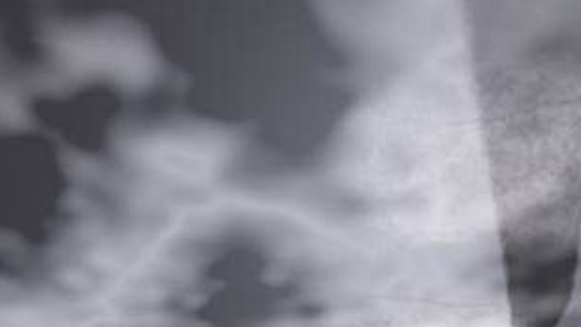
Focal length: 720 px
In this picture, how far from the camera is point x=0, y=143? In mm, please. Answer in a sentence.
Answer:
I'd estimate 88 mm.
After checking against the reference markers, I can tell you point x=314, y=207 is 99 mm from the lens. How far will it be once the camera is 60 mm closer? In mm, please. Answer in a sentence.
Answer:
Going by the figure you gave, it's 39 mm.
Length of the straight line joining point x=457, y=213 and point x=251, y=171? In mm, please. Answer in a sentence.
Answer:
I get 30 mm.
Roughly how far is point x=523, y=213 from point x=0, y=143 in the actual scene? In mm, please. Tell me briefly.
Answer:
Straight line: 70 mm.
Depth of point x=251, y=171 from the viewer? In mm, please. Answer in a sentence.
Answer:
That's 94 mm.
